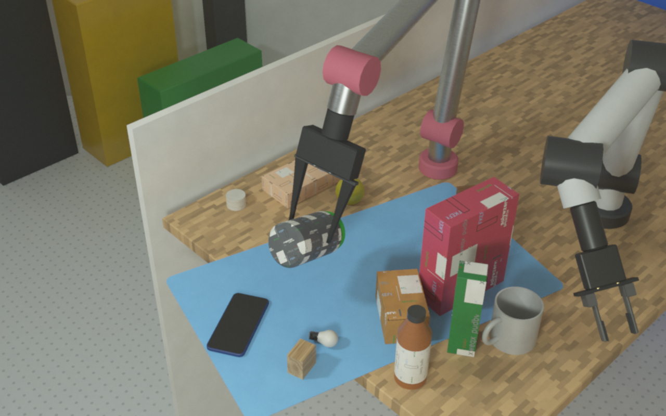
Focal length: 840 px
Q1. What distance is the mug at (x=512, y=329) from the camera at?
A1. about 1.46m

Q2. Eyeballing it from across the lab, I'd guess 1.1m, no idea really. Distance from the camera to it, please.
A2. about 1.46m

